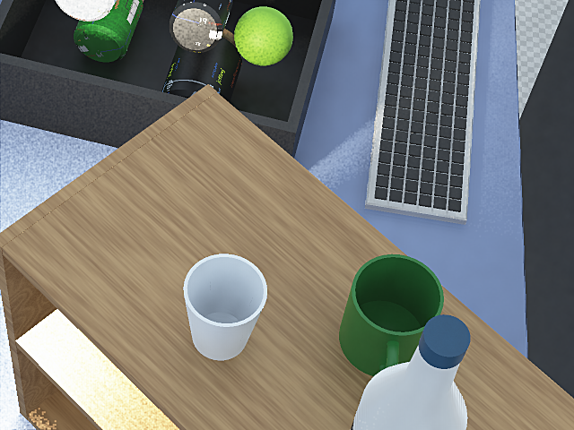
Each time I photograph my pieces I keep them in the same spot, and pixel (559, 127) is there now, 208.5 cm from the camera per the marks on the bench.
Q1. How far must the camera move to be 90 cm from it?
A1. Going by the figure you gave, it's 118.5 cm.

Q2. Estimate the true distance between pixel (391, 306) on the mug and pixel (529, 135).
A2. It comes to 119.4 cm.

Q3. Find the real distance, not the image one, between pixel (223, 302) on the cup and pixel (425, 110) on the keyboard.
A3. 68.2 cm

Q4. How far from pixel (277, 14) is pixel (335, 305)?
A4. It comes to 59.8 cm.

